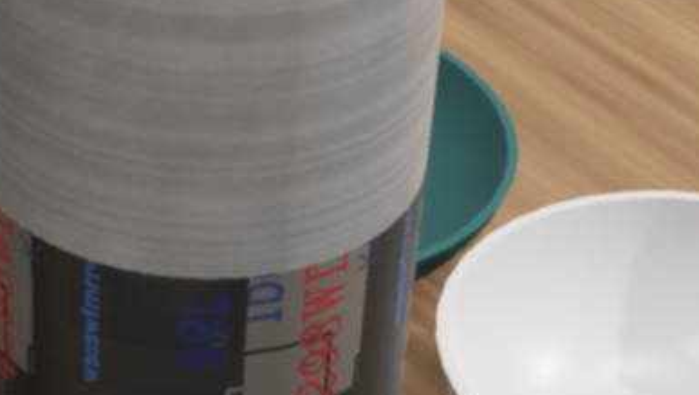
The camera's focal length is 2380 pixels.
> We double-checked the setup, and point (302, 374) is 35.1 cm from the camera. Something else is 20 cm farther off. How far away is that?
55.1 cm
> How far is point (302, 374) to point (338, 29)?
5.9 cm
